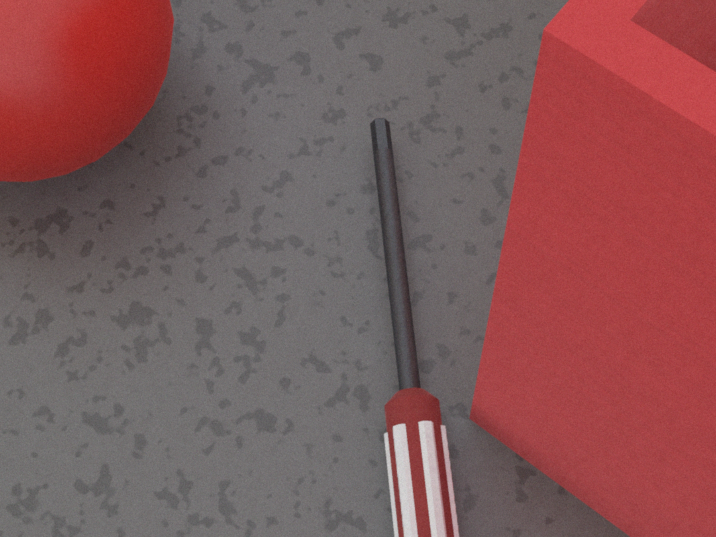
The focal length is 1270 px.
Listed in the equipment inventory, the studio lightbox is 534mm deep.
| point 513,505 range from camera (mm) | 318 |
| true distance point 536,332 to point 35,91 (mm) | 134 |
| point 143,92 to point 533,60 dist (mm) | 117 |
